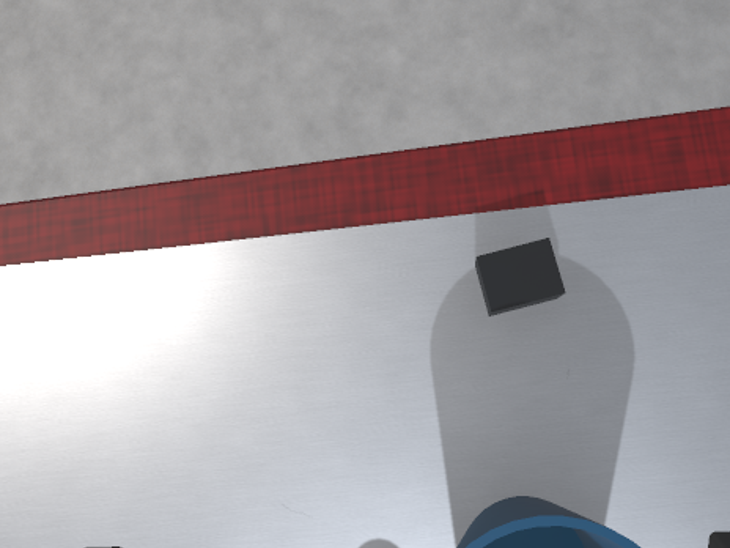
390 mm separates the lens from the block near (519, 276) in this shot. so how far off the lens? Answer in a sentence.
No need to estimate: it's 390 mm.

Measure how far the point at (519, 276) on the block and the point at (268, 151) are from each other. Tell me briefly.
Straight line: 1313 mm.

